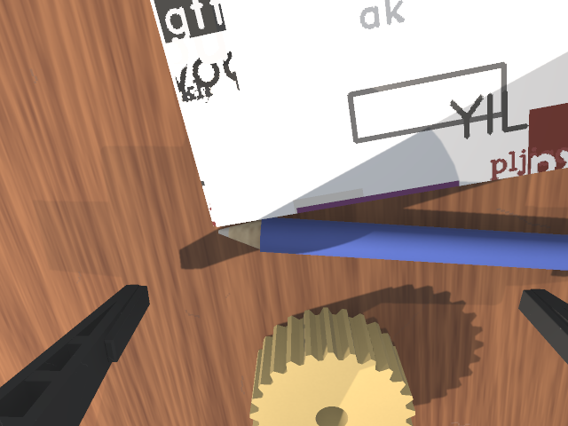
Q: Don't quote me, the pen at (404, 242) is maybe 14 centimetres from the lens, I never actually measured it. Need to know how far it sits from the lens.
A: I'd estimate 11 centimetres.
